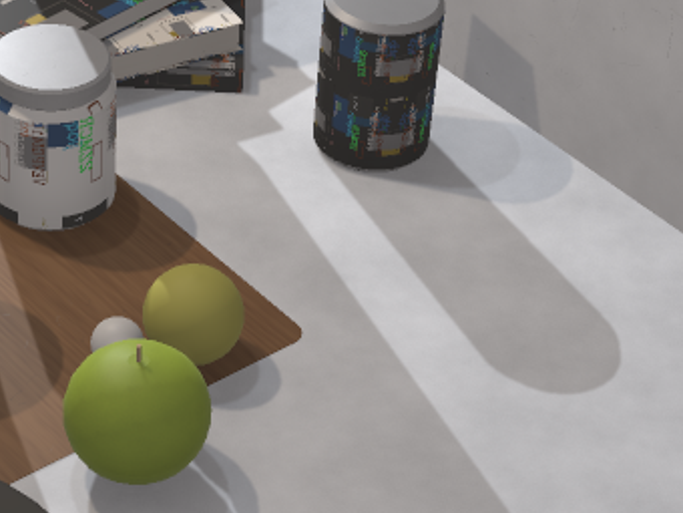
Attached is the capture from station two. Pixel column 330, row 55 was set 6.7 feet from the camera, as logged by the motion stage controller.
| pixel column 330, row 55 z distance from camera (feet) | 6.7 |
